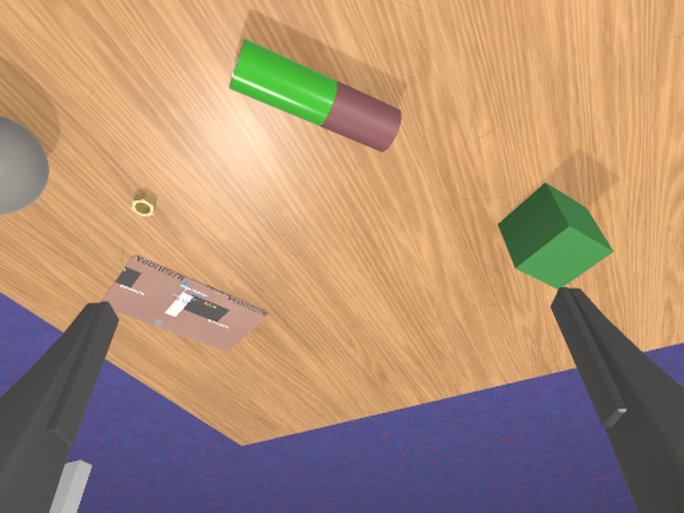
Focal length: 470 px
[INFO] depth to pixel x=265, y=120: 20 cm.
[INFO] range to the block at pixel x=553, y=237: 21 cm.
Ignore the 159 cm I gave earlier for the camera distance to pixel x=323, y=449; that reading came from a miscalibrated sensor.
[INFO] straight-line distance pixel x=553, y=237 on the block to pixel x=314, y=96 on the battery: 12 cm.
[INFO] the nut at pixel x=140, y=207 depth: 23 cm.
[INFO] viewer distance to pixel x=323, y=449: 253 cm.
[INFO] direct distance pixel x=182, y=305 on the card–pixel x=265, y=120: 14 cm.
